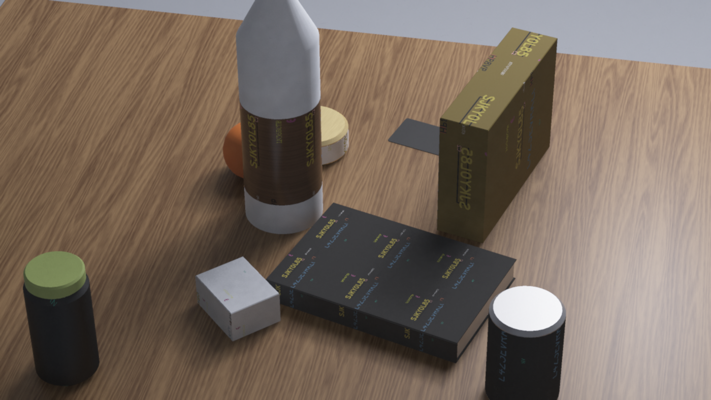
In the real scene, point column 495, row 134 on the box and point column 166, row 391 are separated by 0.44 m, point to point.
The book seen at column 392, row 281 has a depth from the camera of 1.84 m.
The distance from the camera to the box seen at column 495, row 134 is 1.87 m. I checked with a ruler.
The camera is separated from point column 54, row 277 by 1.69 m.
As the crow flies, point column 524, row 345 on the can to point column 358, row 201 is 0.4 m.
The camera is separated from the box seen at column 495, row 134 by 1.87 m.
